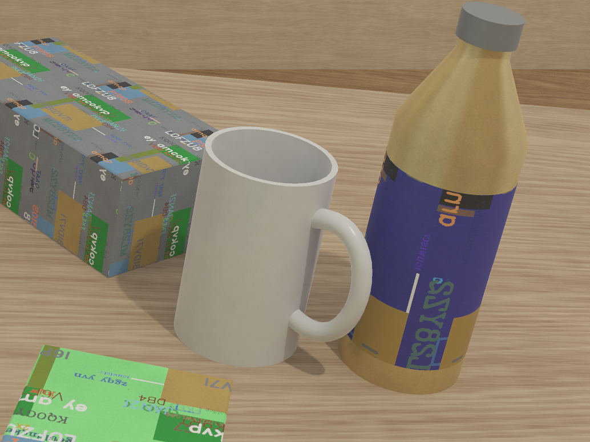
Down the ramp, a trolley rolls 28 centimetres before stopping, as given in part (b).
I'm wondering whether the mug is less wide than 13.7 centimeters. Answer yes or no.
Yes
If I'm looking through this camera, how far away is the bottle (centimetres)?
Approx. 60.9 centimeters
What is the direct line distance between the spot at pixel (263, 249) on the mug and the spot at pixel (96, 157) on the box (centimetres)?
Approx. 12.2 centimeters
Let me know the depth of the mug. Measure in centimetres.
Approx. 61.6 centimeters
